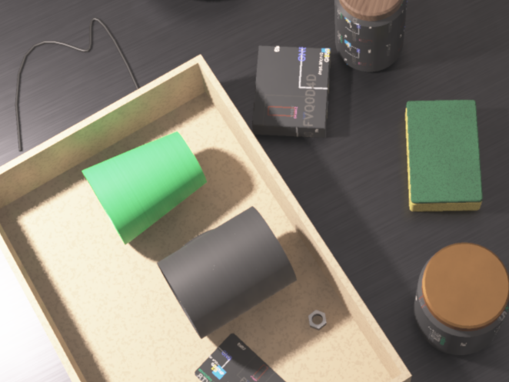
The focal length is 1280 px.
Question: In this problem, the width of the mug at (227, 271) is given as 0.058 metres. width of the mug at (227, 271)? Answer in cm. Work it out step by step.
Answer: Physical size ≈ 5.8 cm (from the question)
There's nothing to calculate: the width is 5.8 cm.
